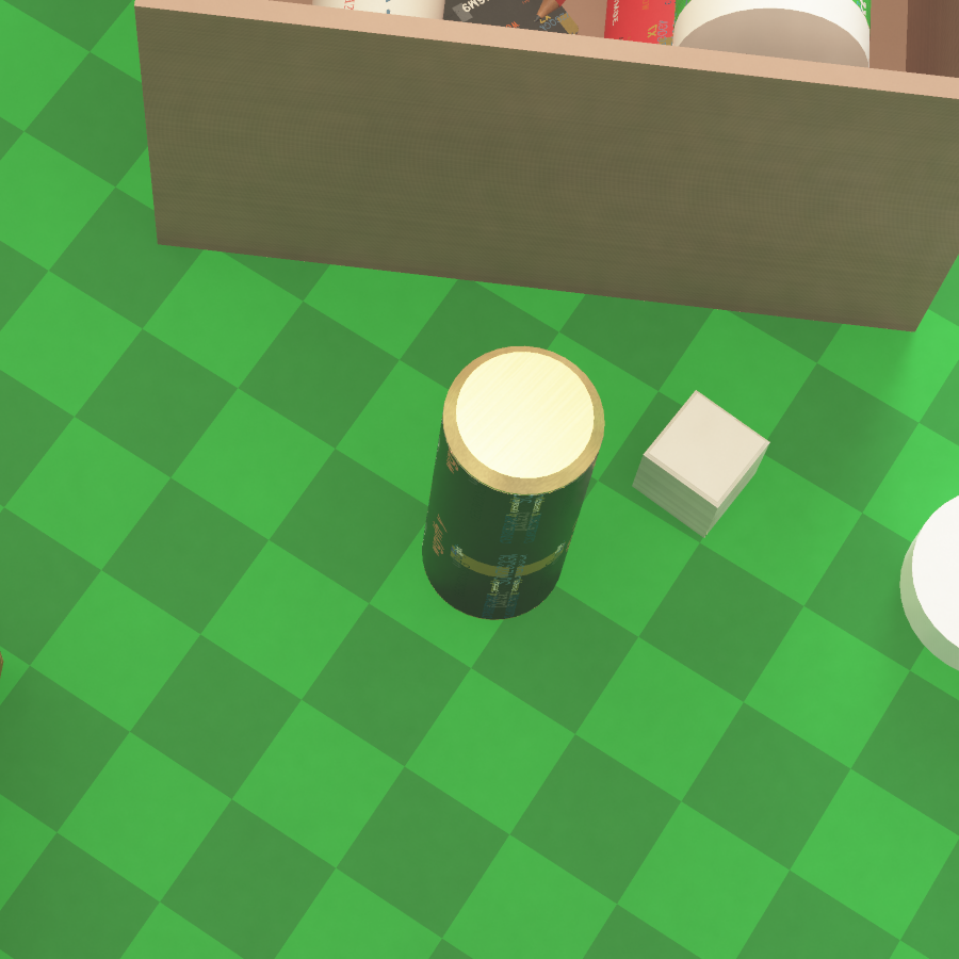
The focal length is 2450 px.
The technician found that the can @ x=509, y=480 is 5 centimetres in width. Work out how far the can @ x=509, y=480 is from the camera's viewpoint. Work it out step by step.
True span ≈ 5.0 cm (given)
Edges: (436, 460), (581, 505)
Span in the image = √((581 − 436)² + (505 − 460)²) = 152 px
Distance from the camera = focal length × true span ÷ span in the image = 2450 × 5.0 ÷ 152 = 80.6 cm
